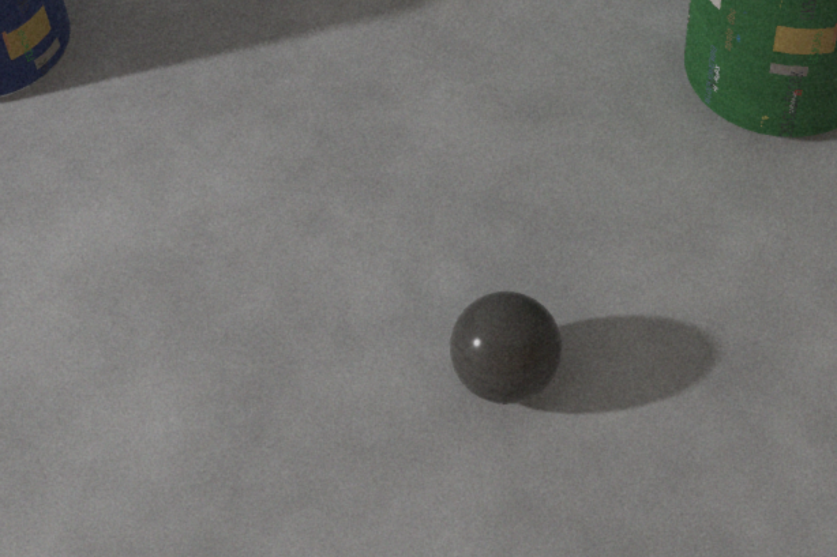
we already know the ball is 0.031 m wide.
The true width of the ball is 0.031 m.
